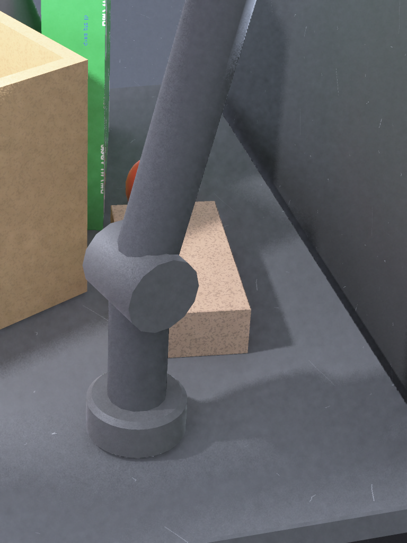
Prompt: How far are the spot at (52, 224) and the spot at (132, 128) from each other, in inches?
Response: 13.9

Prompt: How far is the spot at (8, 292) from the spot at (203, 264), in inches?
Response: 6.5

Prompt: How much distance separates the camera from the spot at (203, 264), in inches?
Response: 46.8

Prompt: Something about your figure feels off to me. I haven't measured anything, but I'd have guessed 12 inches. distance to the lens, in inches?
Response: 46.8

